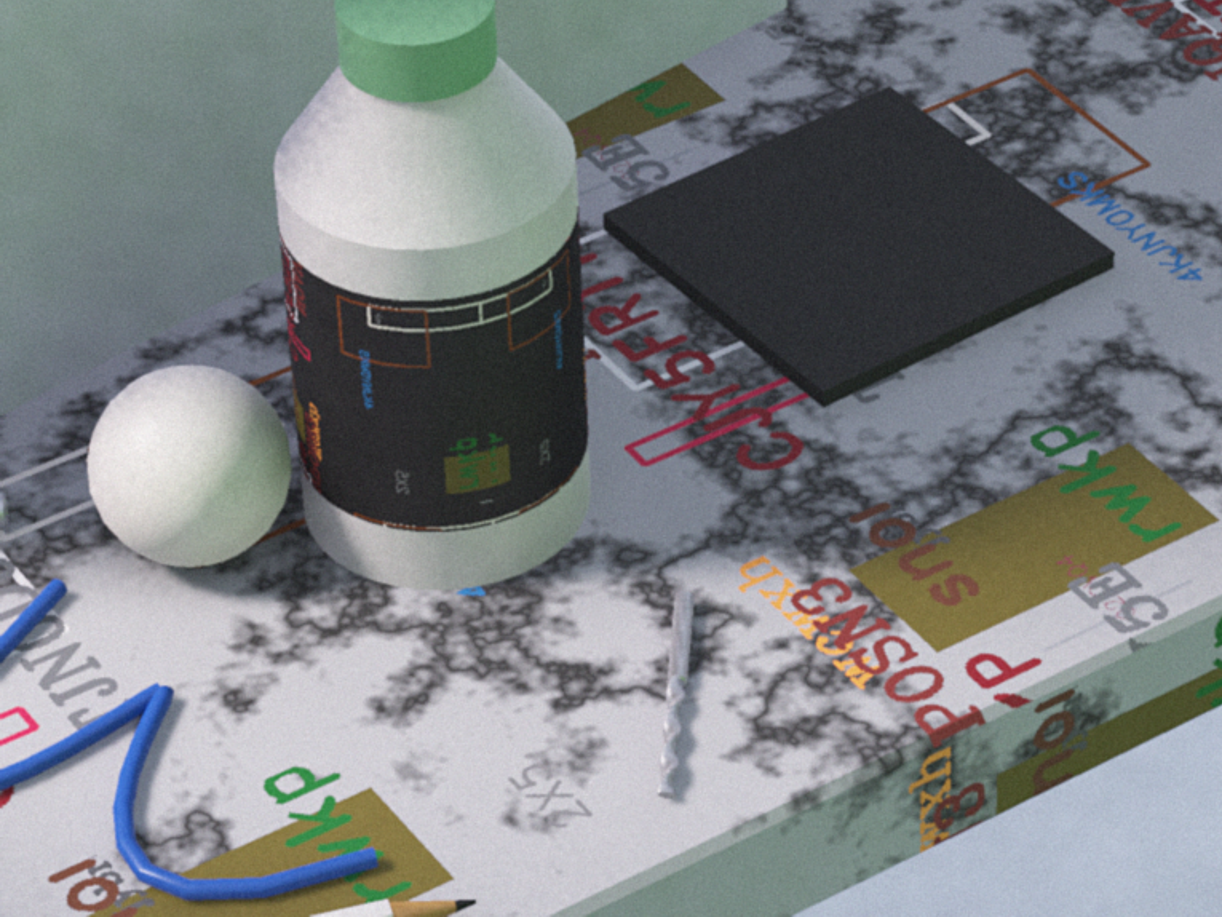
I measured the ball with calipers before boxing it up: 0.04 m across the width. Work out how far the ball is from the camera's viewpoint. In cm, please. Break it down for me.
Actual span ≈ 4.0 cm (from the question)
Edges: (118, 536), (259, 395)
Apparent span = √((259 - 118)² + (536 - 395)²) = 199 px
Focal length ≈ 5080 px
Depth = focal length · actual span / apparent span = 5080 · 4.0 / 199 = 102.1 cm
